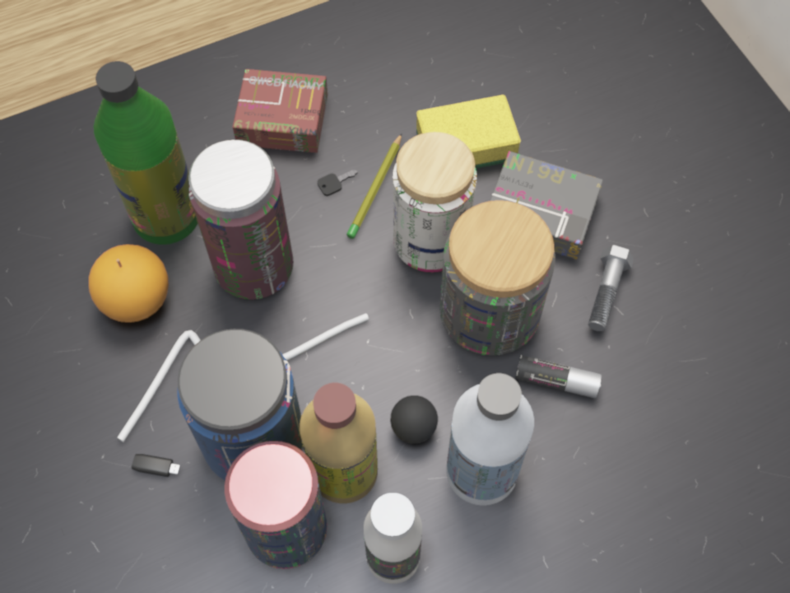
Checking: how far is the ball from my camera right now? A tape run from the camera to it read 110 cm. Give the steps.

Distance from the camera = 110.0 cm (from the question)
Answer: 110.0 cm
